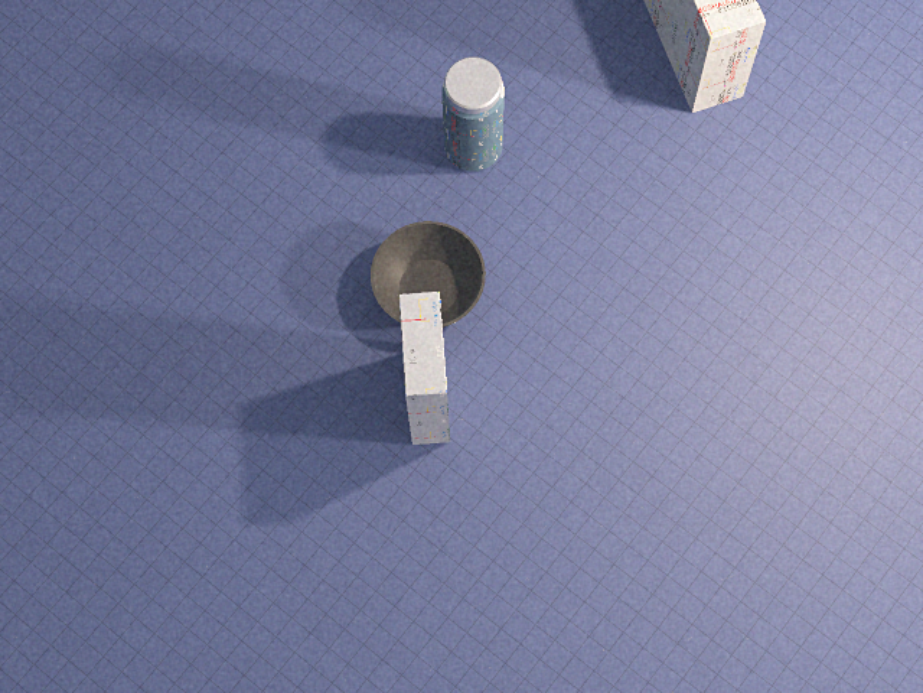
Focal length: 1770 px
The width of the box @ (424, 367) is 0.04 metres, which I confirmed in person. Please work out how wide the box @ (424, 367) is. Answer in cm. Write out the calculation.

Actual span = 4.0 cm (from the question)
There's nothing to calculate: the width is 4.0 cm.
